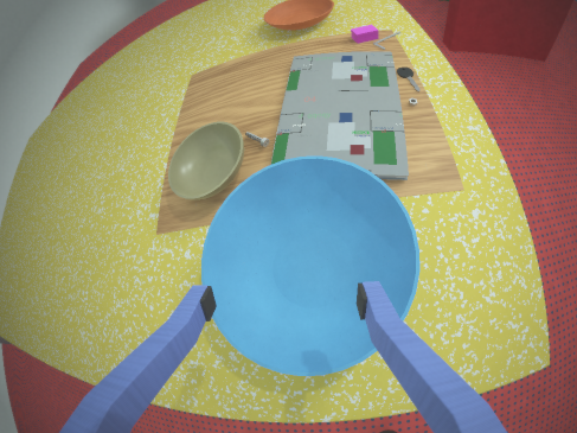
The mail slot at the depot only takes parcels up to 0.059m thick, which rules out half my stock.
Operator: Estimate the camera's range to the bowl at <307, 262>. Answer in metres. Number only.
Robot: 0.242
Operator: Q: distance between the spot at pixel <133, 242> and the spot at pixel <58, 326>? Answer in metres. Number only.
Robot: 0.296
